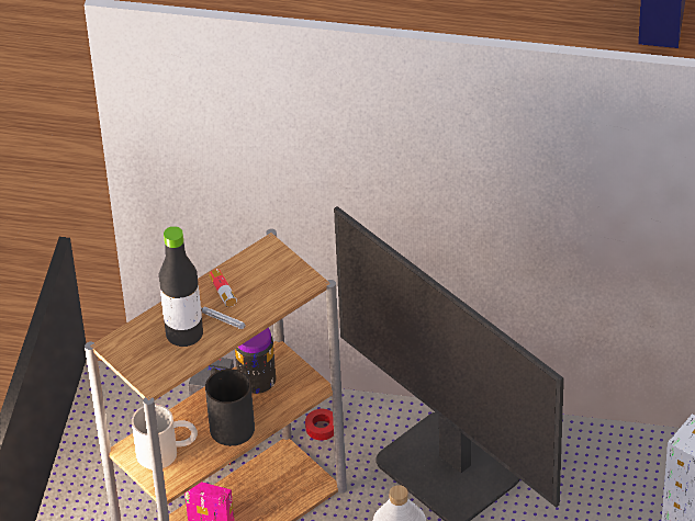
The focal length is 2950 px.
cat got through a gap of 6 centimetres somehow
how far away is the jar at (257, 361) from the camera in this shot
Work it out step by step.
True size ~ 6.2 cm
Opposite edges: (237, 363), (274, 359)
Apparent size = sqrt((274 - 237)**2 + (363 - 359)**2) = 37 px
Depth = focal length * true size / apparent size = 2950 * 6.2 / 37 = 494.3 cm
